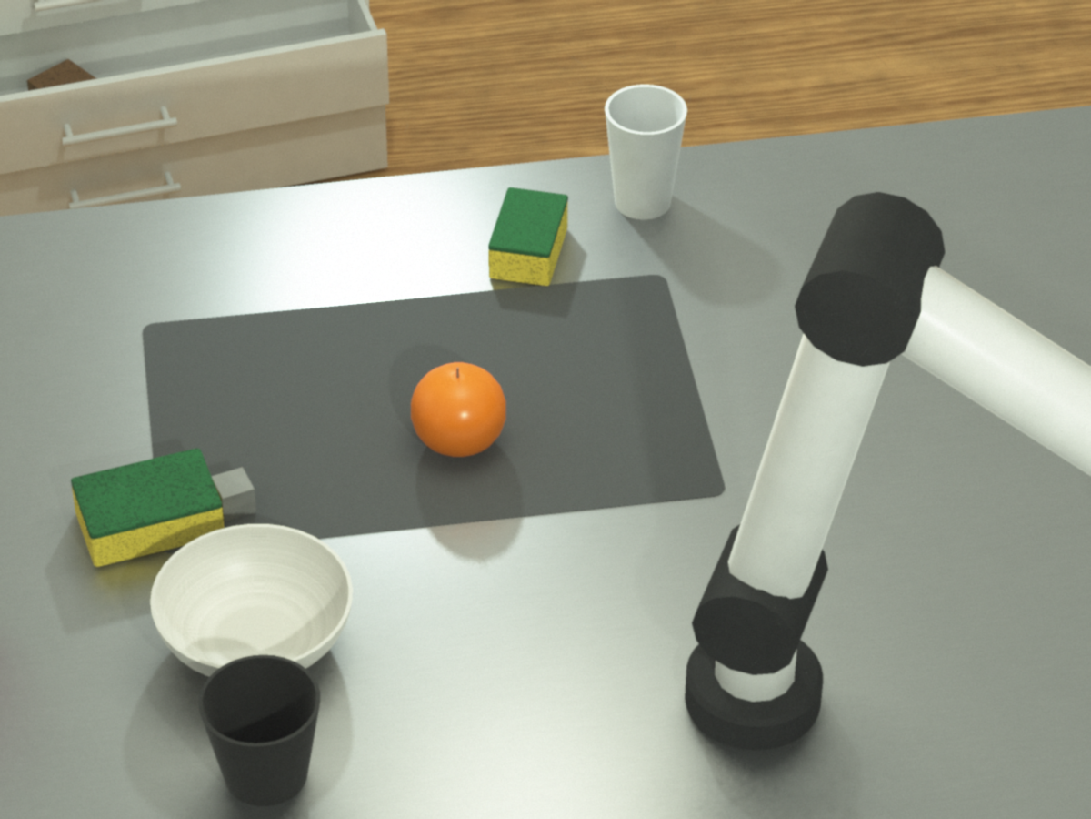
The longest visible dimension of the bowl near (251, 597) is 0.16 m.
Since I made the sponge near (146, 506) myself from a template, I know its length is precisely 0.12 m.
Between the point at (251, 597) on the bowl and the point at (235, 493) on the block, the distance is 0.1 m.
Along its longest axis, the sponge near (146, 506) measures 0.12 m.
